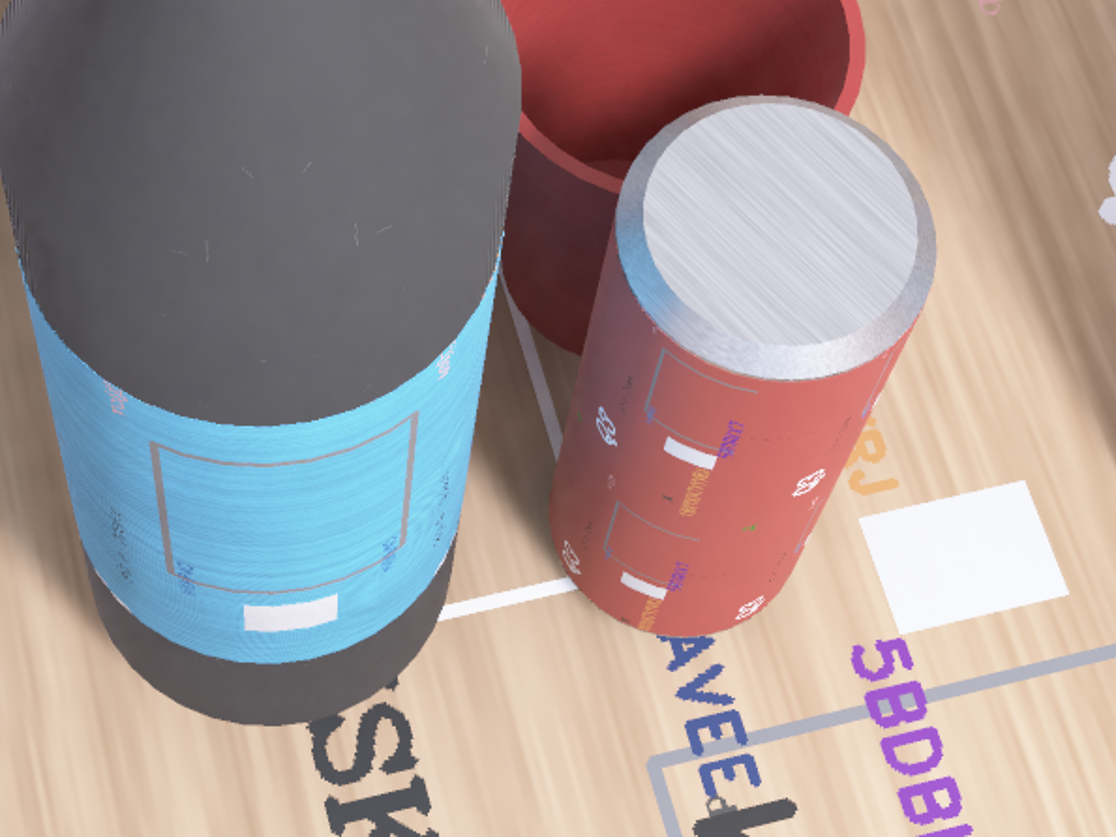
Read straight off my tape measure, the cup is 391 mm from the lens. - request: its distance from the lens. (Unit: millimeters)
391 mm
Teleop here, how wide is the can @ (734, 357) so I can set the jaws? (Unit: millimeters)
About 39 mm
